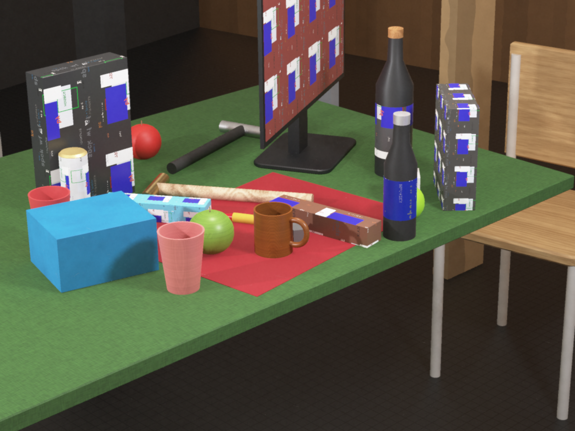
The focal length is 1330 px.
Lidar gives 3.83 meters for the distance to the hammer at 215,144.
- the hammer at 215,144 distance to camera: 3.83 meters
